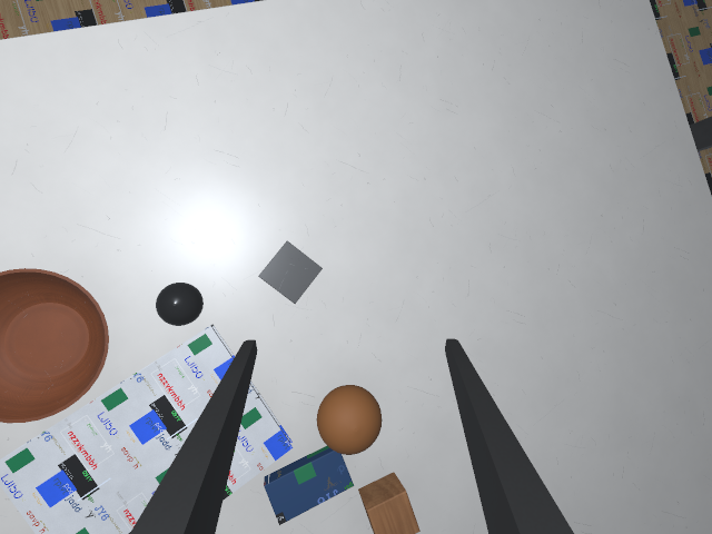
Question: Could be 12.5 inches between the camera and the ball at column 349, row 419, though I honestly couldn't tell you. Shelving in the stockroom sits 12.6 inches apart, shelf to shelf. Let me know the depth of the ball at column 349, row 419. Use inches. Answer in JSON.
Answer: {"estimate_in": 14.2}

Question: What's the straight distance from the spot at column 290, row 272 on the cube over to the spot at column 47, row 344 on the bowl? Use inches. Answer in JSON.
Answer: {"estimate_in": 9.6}

